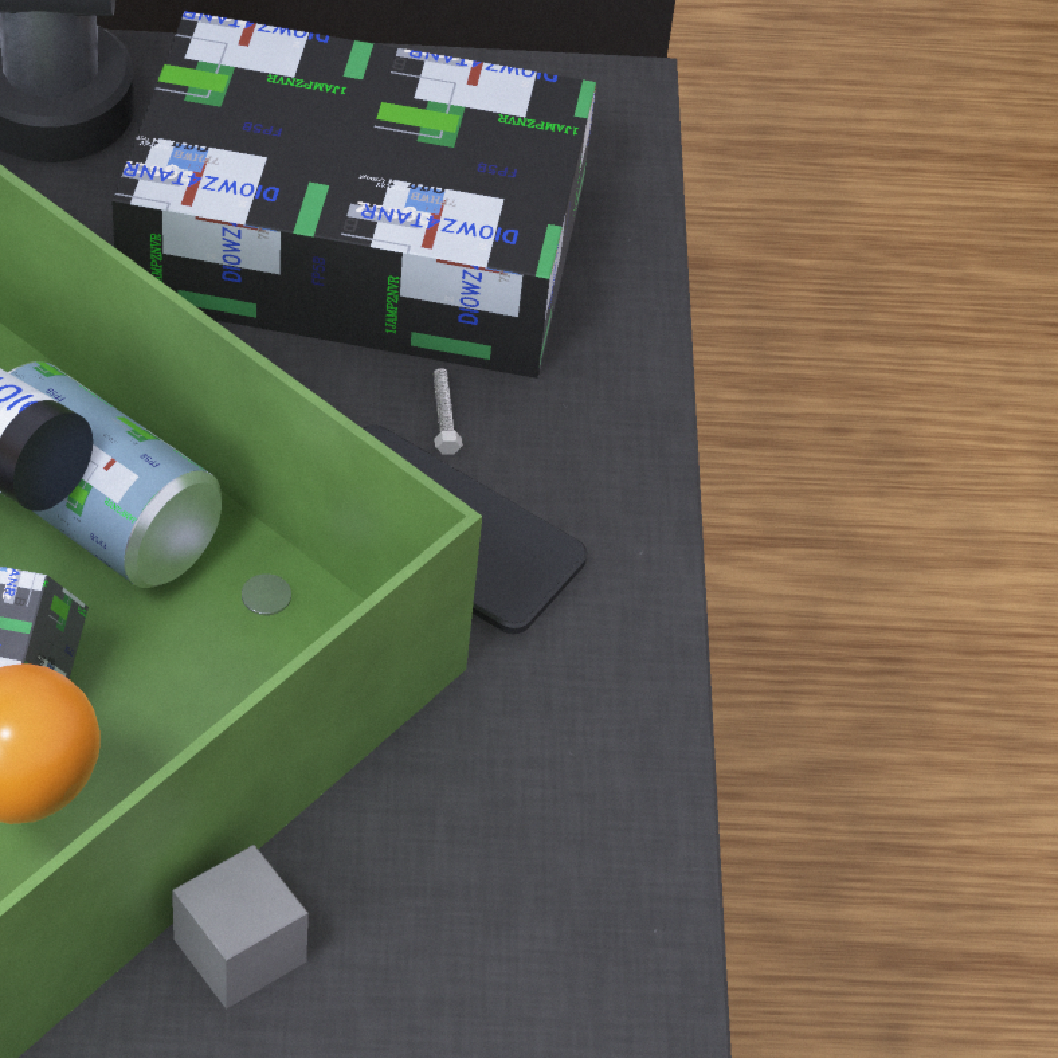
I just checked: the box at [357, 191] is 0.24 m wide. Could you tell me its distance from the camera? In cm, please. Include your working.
Actual size = 24.0 cm (your figure)
Endpoints: (132, 151), (571, 231)
Apparent size = sqrt((571 - 132)^2 + (231 - 151)^2) = 446 px
Focal length: about 2930 px
Distance = focal length * actual size / apparent size = 2930 * 24.0 / 446 = 157.7 cm
